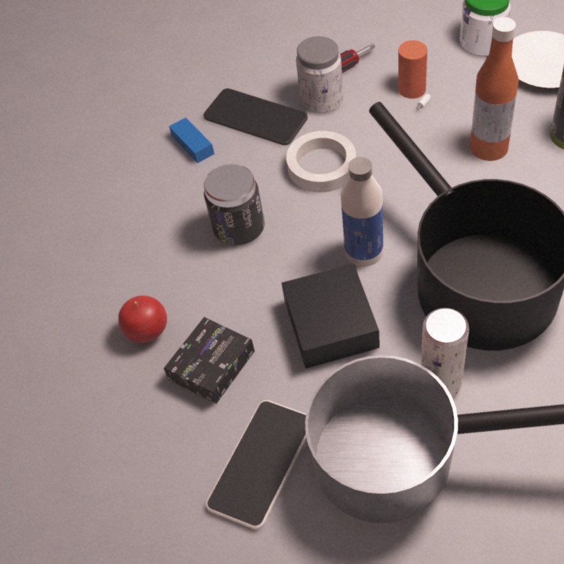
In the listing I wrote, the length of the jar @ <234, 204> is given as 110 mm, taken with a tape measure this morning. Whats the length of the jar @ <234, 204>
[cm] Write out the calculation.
True size ≈ 11.0 cm (your figure)
No estimate is needed, so the answer is 11.0 cm.
